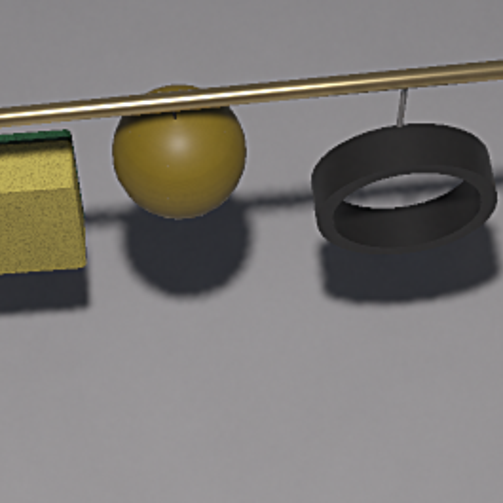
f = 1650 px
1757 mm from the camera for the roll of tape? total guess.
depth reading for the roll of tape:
802 mm.
